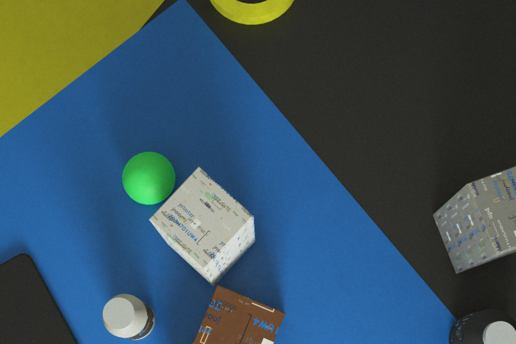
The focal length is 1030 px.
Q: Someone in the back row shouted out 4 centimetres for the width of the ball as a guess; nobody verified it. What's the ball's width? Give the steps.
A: Distance from the camera ≈ 109.3 cm
Edge pixels: (122, 178), (175, 178)
Size in pixels = 175 - 122 = 53 px
Actual size = distance from the camera · size in pixels / focal length = 109.3 · 53 / 1030 = 5.6 cm
